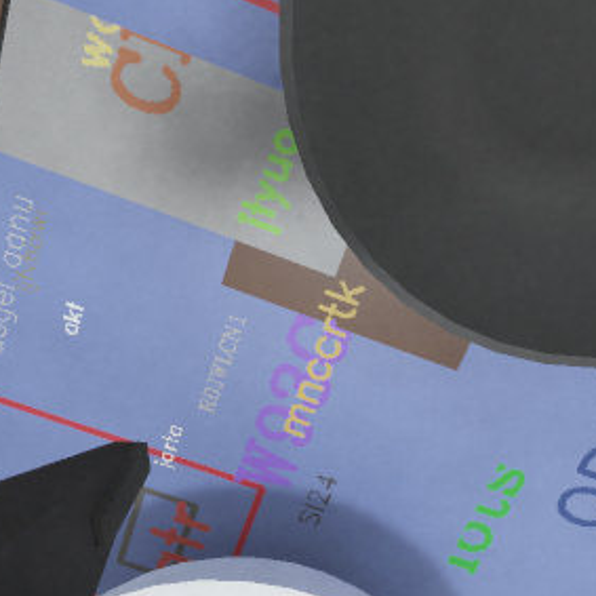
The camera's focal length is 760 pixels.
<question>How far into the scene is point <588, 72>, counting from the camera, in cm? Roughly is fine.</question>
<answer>20 cm</answer>
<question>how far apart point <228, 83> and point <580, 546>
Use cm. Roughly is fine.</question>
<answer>20 cm</answer>
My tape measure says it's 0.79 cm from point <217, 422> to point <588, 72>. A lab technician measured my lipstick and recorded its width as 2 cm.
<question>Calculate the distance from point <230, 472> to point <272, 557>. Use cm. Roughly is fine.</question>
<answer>4 cm</answer>
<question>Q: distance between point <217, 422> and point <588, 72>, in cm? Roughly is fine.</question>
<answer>It looks closer to 16 cm, so I'd double-check that 0.79 cm.</answer>
